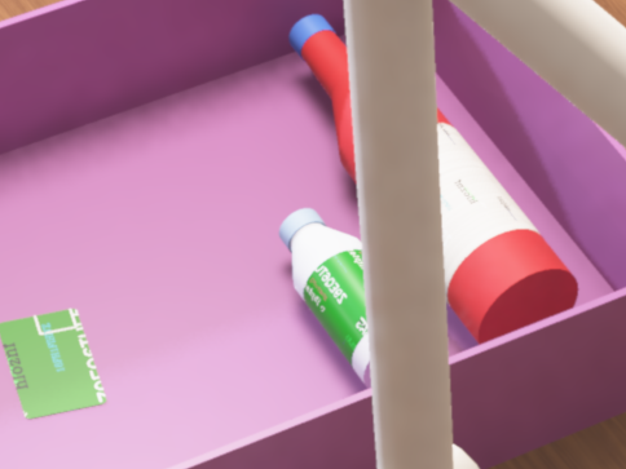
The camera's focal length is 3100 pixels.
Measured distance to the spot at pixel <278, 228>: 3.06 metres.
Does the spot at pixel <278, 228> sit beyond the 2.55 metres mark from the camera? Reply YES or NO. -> YES
